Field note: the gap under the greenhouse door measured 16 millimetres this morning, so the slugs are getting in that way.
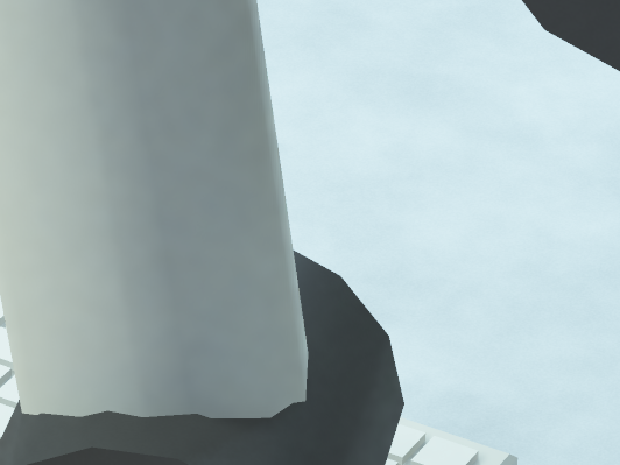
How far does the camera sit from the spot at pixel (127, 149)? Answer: 1044 millimetres
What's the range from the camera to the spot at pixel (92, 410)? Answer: 1086 millimetres
